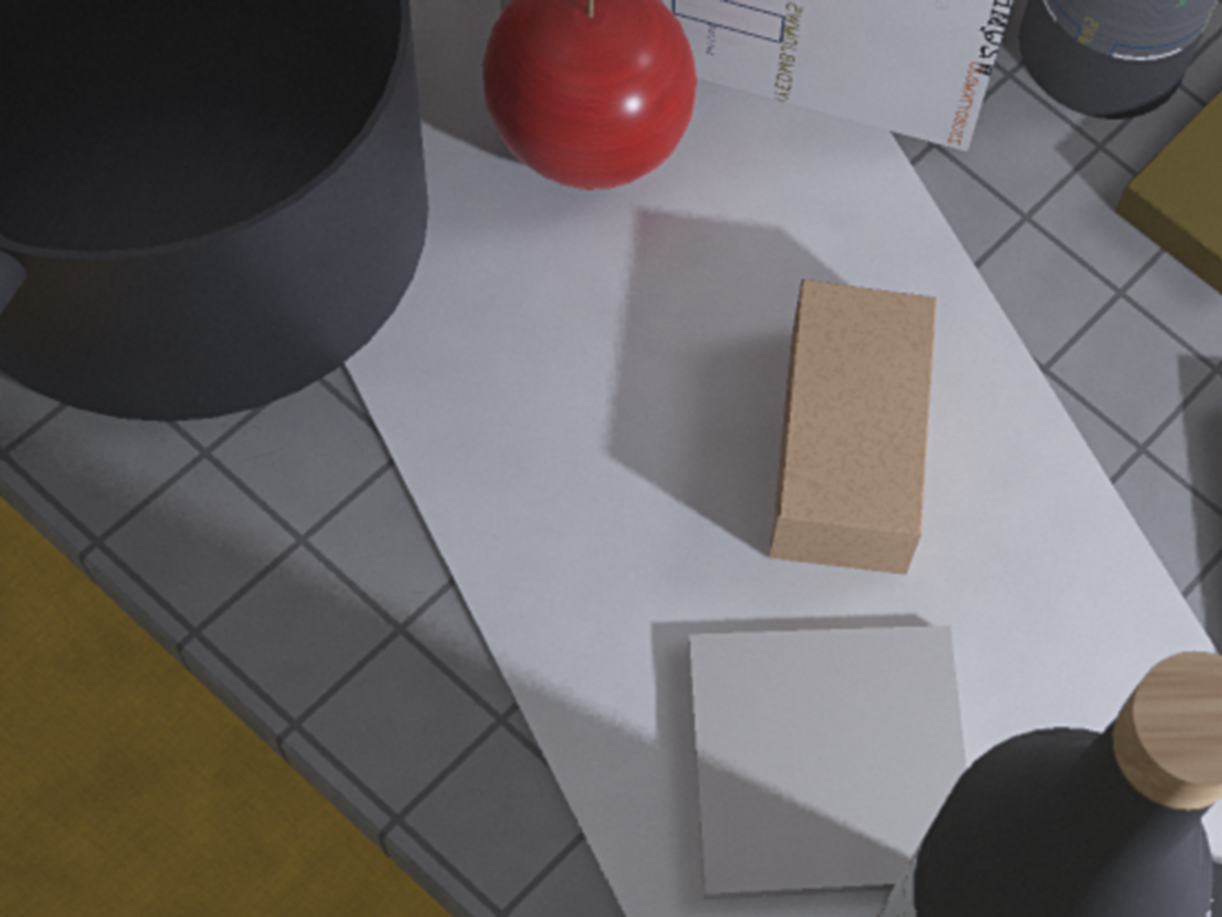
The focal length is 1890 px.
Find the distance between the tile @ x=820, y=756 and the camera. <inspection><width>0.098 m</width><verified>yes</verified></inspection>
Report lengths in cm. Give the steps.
Actual size: about 9.8 cm (your figure)
Opposite edges: (697, 767), (963, 752)
Apparent size = sqrt((963 - 697)^2 + (767 - 752)^2) = 266 px
Depth = focal length * actual size / apparent size = 1890 * 9.8 / 266 = 69.6 cm
